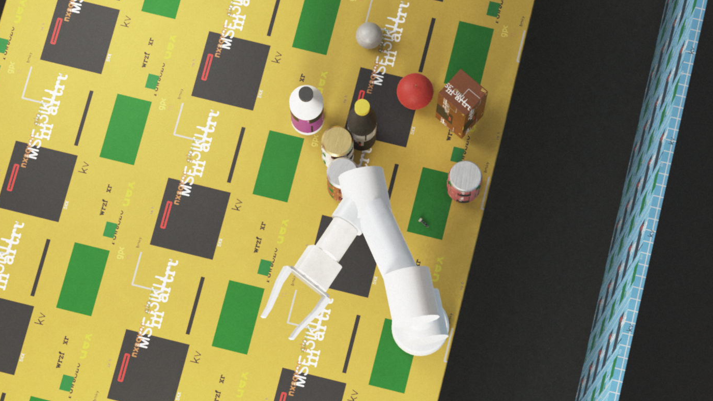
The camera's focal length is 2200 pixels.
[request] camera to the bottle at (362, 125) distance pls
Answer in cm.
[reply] Around 445 cm
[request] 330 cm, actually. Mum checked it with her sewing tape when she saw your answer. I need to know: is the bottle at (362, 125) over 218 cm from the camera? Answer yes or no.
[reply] Yes
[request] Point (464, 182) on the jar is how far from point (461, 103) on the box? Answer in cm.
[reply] Around 12 cm
